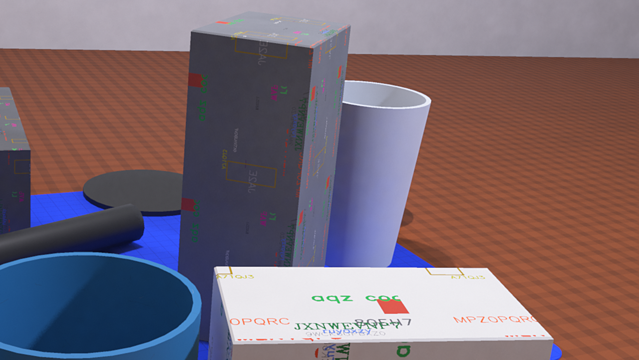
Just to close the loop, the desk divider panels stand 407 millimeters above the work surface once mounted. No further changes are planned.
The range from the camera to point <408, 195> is 744 millimeters.
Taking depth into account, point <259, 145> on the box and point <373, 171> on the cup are 134 millimeters apart.
